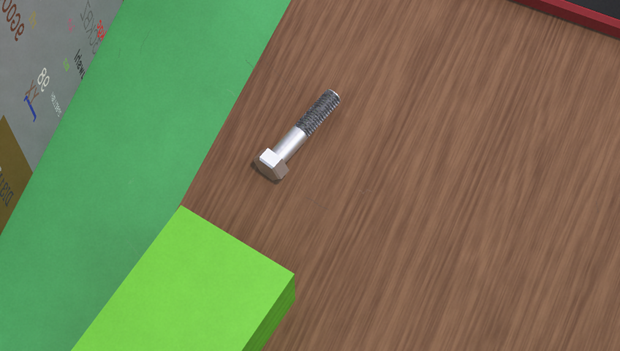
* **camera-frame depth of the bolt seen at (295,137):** 0.342 metres
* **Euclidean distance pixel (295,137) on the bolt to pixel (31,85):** 0.078 metres
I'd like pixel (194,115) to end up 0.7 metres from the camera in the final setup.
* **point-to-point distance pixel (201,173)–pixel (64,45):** 0.055 metres
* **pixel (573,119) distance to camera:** 0.354 metres
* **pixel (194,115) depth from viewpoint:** 0.354 metres
